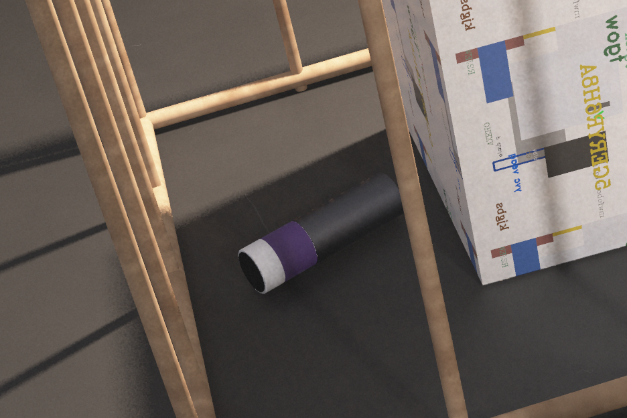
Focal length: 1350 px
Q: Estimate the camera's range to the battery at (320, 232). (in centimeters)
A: Depth: 38.4 centimetres.
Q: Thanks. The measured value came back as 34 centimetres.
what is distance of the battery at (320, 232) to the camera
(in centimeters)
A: It's 34 centimetres away.
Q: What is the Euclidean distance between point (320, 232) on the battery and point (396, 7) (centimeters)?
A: 6 centimetres
